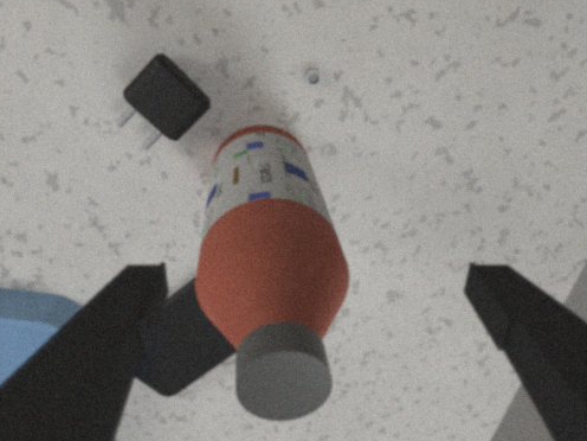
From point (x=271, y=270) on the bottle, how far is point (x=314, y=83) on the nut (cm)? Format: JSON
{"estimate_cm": 14.4}
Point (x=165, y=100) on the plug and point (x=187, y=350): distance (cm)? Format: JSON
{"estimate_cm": 19.2}
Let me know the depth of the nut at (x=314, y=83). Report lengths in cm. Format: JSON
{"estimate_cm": 26.4}
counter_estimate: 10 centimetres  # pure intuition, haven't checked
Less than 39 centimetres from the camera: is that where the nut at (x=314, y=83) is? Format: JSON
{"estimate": true}
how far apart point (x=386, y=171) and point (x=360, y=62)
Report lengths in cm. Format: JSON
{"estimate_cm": 7.2}
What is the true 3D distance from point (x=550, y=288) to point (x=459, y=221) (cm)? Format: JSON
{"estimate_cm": 10.5}
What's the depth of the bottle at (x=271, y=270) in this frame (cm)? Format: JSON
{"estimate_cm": 16}
